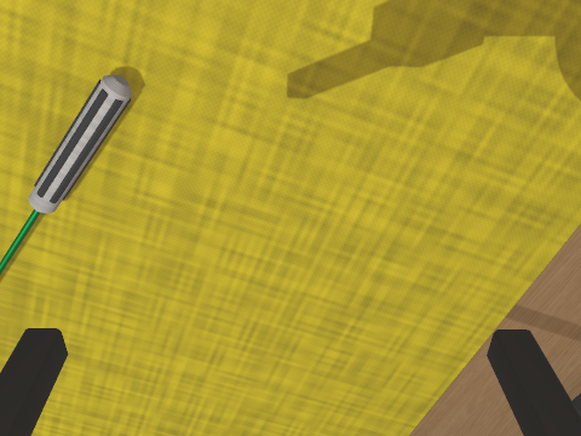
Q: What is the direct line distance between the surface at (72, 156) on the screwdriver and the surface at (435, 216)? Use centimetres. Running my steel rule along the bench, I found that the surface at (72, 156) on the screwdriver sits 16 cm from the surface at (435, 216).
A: 16
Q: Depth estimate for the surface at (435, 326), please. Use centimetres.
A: 27.1
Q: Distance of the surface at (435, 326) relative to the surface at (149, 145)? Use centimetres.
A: 17.1
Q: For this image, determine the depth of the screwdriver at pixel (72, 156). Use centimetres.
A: 20.6
